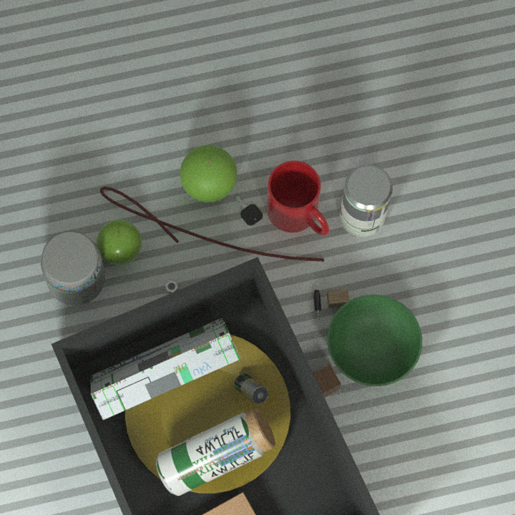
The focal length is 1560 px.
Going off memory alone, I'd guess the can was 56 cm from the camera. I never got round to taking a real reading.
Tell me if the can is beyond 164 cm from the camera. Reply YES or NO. YES
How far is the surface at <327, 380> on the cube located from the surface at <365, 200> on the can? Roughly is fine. about 25 cm
